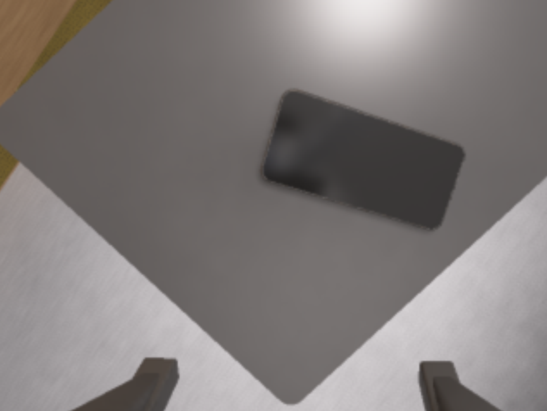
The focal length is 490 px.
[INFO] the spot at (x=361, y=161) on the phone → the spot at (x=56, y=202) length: 21.7 cm.
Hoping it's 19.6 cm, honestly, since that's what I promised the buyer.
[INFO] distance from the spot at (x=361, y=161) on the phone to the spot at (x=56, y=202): 21.7 cm.
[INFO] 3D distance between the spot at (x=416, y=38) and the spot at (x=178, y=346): 28.9 cm.
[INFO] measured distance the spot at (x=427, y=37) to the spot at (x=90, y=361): 34.5 cm.
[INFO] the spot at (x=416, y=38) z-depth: 34.4 cm.
